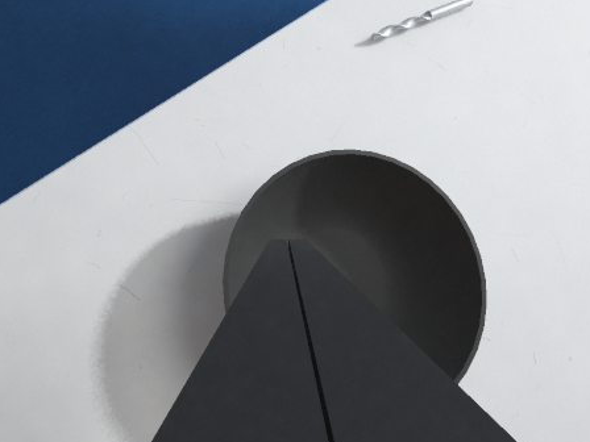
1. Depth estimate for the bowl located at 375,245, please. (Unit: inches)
10.6 in
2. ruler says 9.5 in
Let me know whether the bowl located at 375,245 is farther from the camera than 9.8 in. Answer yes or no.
no
